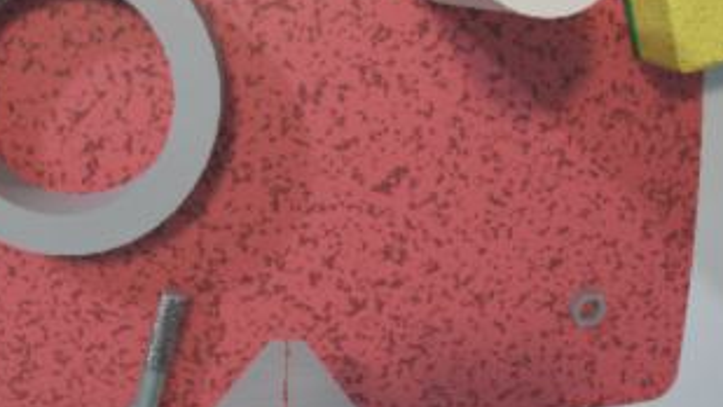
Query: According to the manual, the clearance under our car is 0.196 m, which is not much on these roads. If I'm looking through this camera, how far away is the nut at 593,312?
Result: 0.277 m
